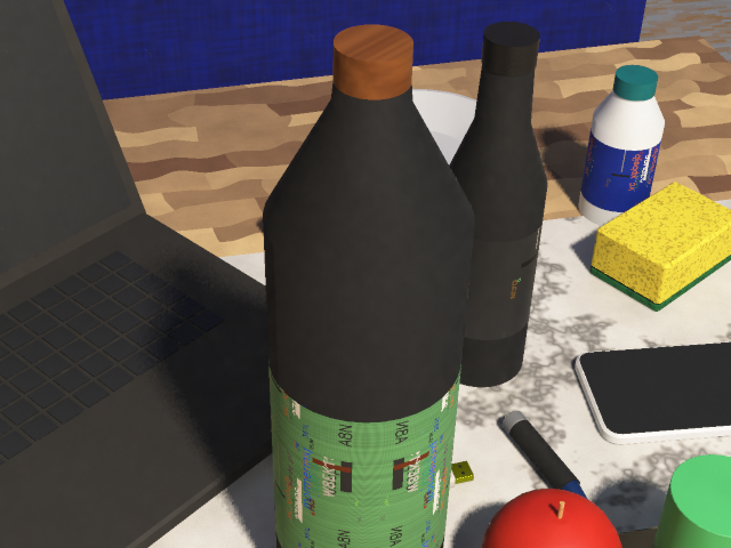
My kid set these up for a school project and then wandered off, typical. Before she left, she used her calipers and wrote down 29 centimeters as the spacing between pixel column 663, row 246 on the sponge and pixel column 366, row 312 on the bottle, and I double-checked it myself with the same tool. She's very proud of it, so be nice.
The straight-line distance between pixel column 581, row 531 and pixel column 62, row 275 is 30.2 centimeters.
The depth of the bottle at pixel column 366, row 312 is 33.5 centimeters.
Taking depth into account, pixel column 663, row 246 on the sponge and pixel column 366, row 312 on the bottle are 29 centimeters apart.
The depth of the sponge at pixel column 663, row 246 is 58.2 centimeters.
